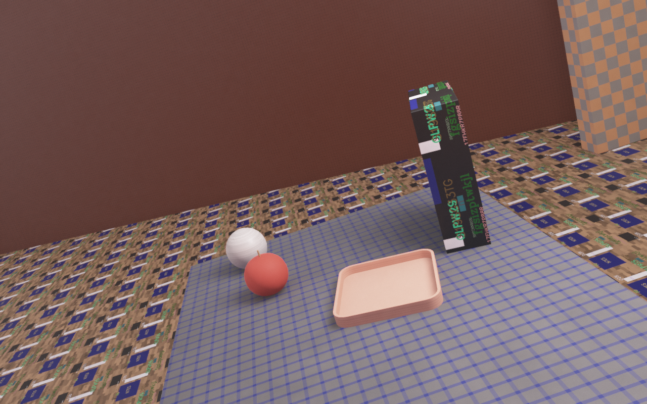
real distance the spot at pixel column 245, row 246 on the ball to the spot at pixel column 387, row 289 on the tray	27.2 centimetres
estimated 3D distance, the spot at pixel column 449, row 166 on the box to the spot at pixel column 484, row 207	18.3 centimetres
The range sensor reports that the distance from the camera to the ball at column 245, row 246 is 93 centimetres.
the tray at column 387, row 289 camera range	75.6 centimetres
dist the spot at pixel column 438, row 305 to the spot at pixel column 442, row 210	14.9 centimetres
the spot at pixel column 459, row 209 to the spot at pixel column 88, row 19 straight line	352.1 centimetres
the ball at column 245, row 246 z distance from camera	93 centimetres
